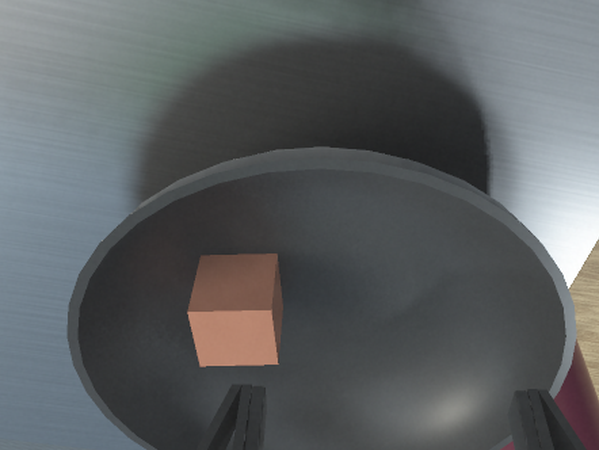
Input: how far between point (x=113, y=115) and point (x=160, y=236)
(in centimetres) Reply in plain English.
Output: Between point (x=113, y=115) and point (x=160, y=236), the distance is 3.8cm.
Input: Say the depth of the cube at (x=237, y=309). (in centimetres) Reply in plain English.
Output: The cube at (x=237, y=309) is at a depth of 20.4cm.
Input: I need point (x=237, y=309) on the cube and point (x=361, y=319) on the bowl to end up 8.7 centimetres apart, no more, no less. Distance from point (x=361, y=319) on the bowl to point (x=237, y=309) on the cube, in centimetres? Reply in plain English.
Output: As the crow flies, point (x=237, y=309) on the cube to point (x=361, y=319) on the bowl is 5.5cm.
